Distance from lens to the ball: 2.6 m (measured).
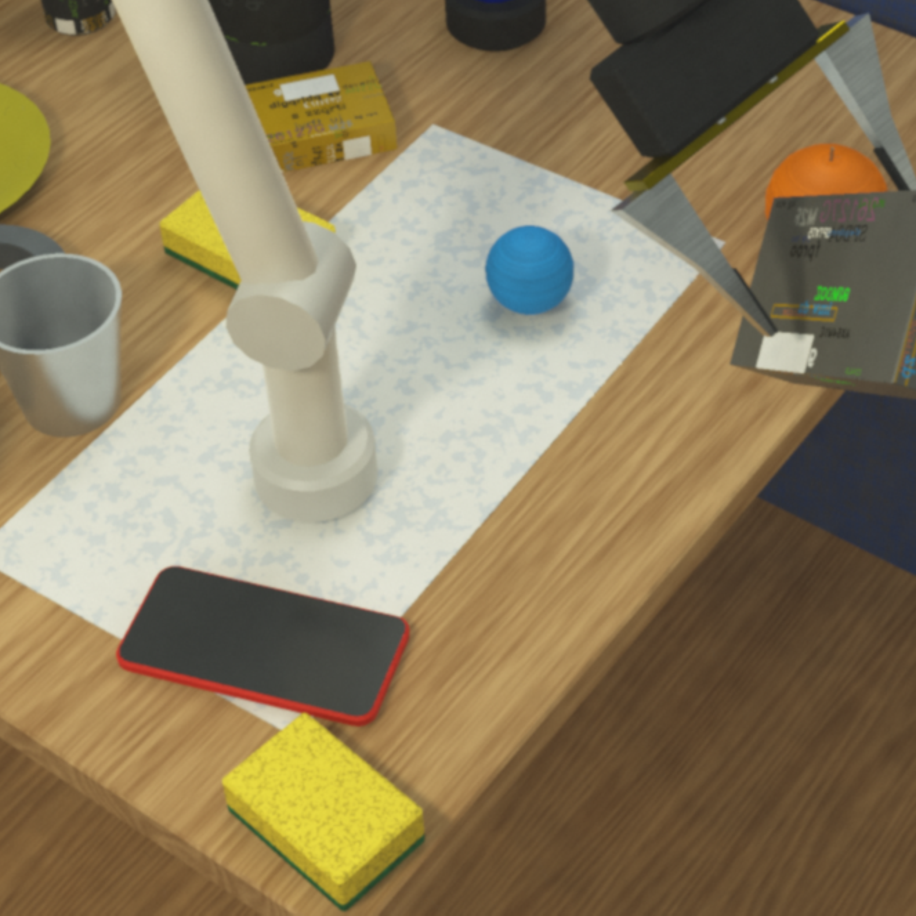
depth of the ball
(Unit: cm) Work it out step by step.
Distance from the camera = 260.0 cm (as stated)
There's nothing to calculate: the depth is 260.0 cm.
